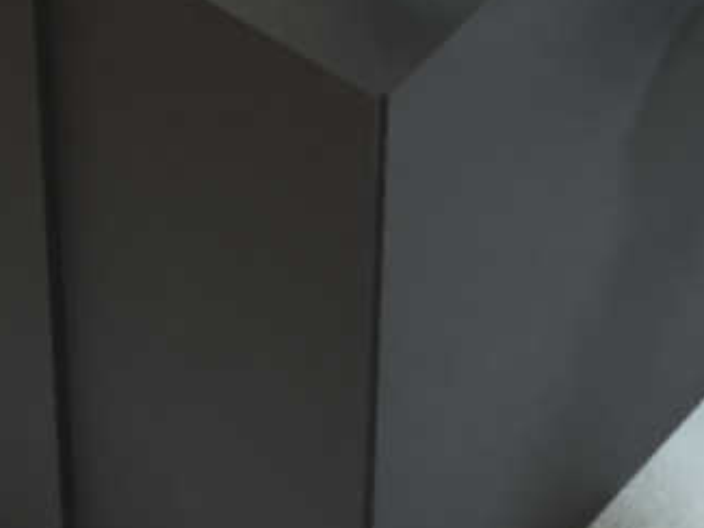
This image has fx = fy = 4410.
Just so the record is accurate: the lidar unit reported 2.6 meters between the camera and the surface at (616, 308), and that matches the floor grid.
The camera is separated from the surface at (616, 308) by 2.6 meters.
